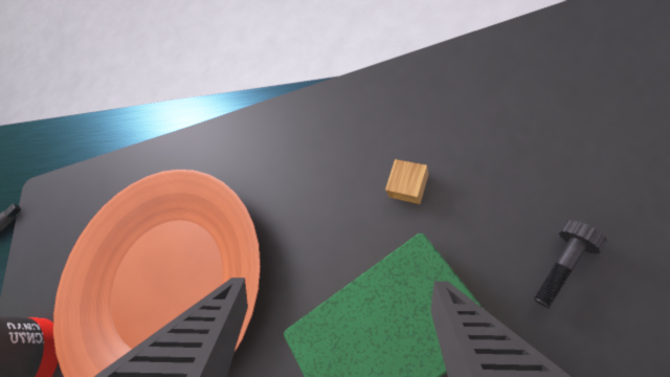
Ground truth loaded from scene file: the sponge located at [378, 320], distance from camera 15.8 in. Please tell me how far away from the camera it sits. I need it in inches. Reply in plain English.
Seen from the camera, the sponge located at [378, 320] lies at a depth of 15.8 in.
